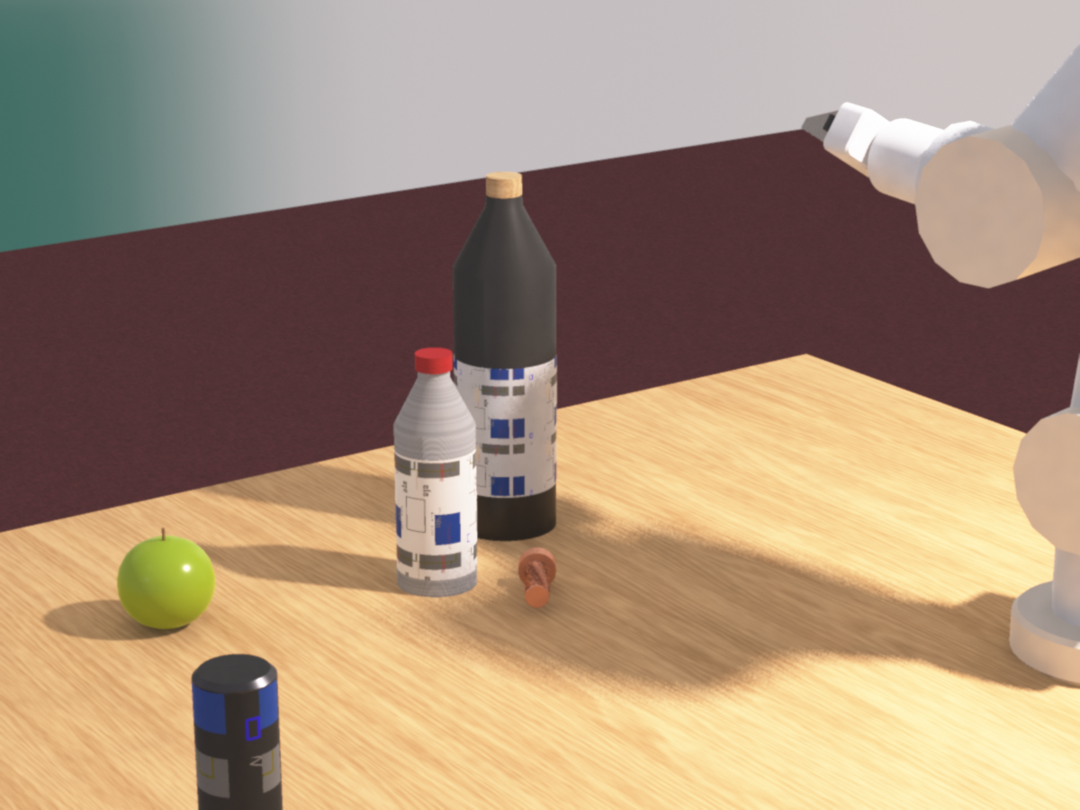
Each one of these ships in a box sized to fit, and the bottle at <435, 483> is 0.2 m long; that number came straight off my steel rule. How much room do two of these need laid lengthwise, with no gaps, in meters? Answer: 0.4 m.
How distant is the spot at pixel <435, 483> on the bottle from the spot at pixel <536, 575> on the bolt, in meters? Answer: Roughly 0.11 m.
